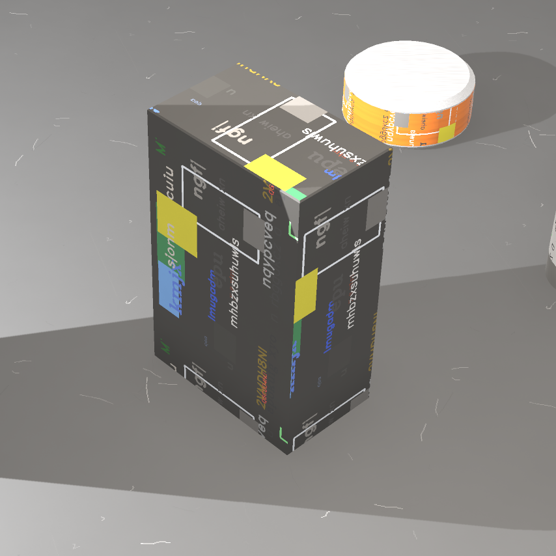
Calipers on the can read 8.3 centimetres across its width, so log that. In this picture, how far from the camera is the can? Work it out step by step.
Physical span ≈ 8.3 cm, as given
Edges: (343, 90), (473, 99)
Span in the image = √((473 - 343)² + (99 - 90)²) = 130 px
Focal length ≈ 1510 px
Distance = focal length × physical span / span in the image = 1510 × 8.3 / 130 = 96.4 cm
